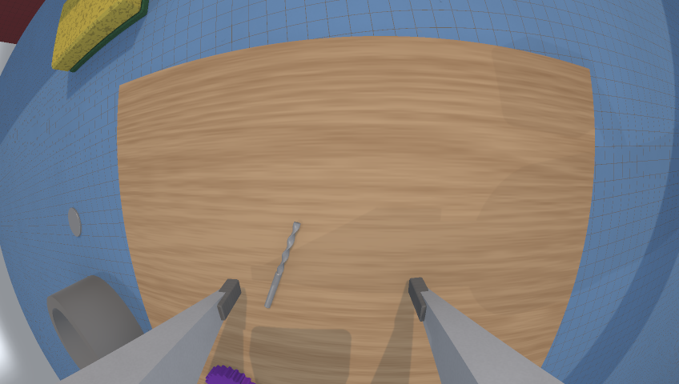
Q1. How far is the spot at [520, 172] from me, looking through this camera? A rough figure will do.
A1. Roughly 10 centimetres

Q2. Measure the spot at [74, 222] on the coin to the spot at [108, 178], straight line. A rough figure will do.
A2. Roughly 7 centimetres

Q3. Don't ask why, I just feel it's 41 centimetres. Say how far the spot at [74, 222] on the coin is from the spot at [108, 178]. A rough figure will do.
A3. Roughly 7 centimetres

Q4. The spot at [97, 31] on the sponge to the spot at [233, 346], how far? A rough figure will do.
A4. Roughly 22 centimetres

